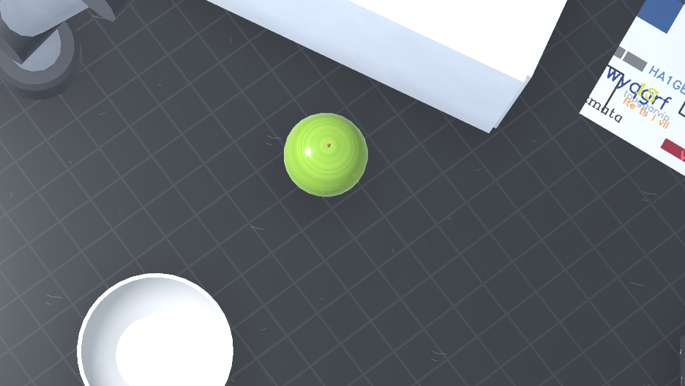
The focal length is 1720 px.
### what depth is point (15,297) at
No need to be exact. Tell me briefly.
It's about 1.3 m away.

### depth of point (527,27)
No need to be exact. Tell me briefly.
1.2 m or so.

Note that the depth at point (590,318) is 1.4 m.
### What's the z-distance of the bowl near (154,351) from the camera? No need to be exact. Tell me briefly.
1.4 m.

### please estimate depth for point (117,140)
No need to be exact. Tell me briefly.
Depth: 1.4 m.

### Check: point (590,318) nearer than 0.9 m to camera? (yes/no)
no

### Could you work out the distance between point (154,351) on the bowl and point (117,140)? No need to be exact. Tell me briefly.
It comes to 0.2 m.

